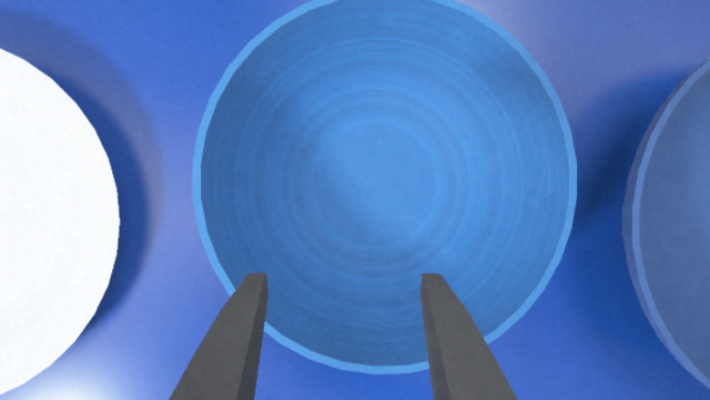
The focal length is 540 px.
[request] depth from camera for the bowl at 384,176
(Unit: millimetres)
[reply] It's about 255 mm away.
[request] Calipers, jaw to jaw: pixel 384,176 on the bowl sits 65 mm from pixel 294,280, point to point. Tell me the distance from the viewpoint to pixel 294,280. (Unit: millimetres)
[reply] It's 235 mm away.
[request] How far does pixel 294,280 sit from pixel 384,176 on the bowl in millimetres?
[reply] No need to estimate: it's 65 mm.
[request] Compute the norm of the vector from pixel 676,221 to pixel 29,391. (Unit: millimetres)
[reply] I get 319 mm.
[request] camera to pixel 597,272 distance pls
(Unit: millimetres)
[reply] The depth is 267 mm.
